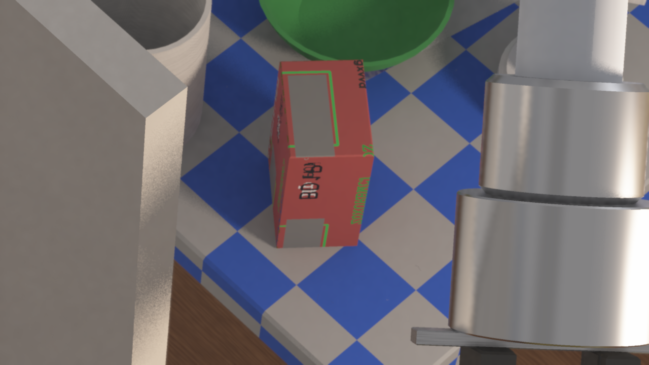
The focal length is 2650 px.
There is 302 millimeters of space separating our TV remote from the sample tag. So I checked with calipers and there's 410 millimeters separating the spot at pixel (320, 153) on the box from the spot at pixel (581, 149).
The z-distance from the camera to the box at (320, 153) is 1399 millimeters.
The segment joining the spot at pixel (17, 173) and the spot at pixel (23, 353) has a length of 143 millimeters.
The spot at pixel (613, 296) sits 1001 millimeters from the camera.
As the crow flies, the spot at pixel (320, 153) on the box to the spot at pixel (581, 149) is 410 millimeters.
